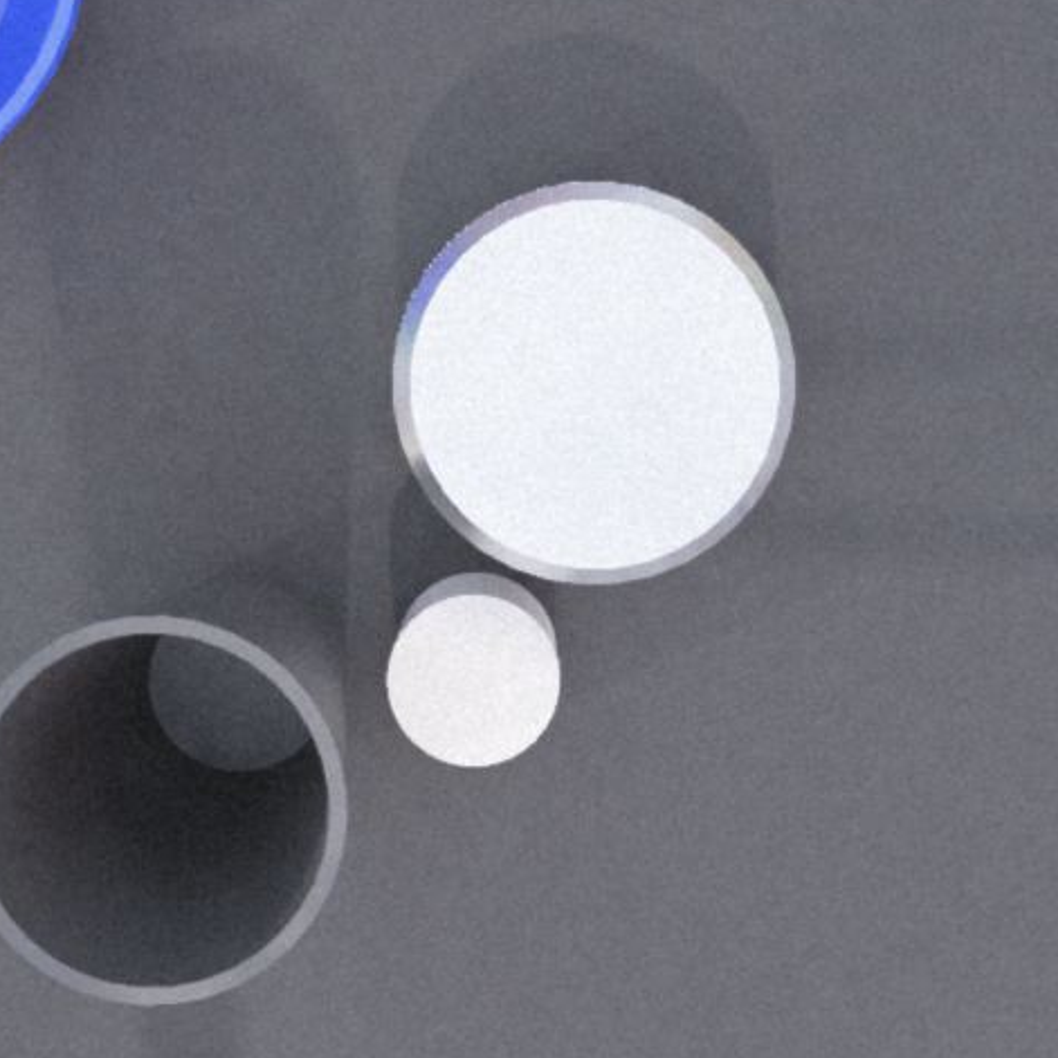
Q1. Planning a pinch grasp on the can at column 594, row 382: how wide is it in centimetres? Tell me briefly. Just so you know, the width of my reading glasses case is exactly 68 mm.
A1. The width across the can at column 594, row 382 works out to 8.4cm.

